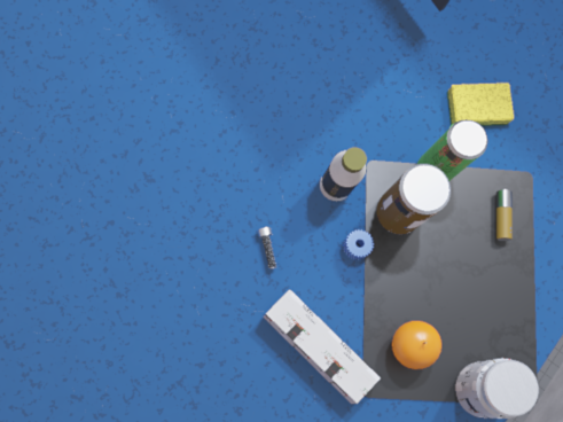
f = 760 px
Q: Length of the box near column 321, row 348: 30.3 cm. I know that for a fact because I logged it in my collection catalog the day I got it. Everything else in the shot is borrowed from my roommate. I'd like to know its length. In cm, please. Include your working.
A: Real size: about 30.3 cm (given)
Answer: 30.3 cm
